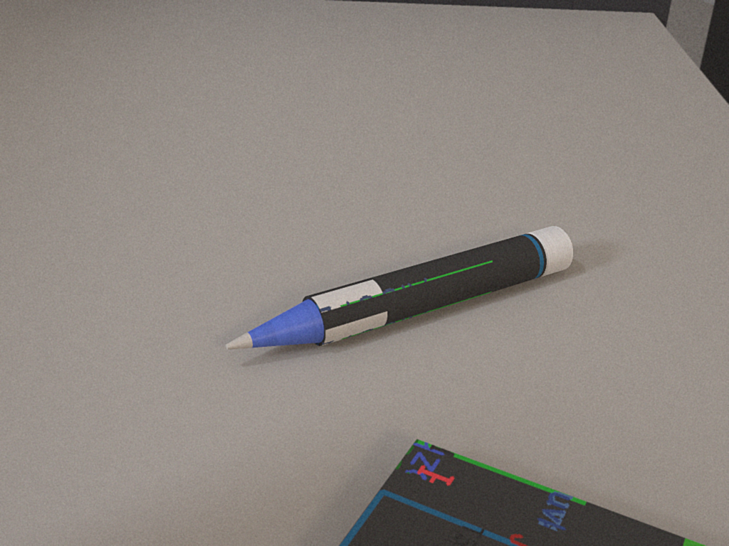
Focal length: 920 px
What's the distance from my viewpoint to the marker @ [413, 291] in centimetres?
32.7 cm

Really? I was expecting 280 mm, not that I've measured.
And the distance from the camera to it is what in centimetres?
32.7 cm

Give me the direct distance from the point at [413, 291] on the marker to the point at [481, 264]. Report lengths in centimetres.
3.1 cm

